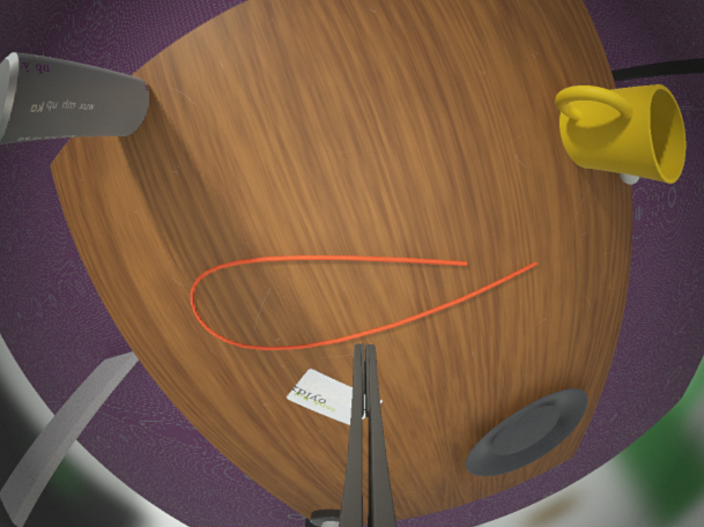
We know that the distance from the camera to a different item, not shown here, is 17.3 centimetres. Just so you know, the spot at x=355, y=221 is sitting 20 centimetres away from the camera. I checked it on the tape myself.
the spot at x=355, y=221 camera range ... 20 centimetres
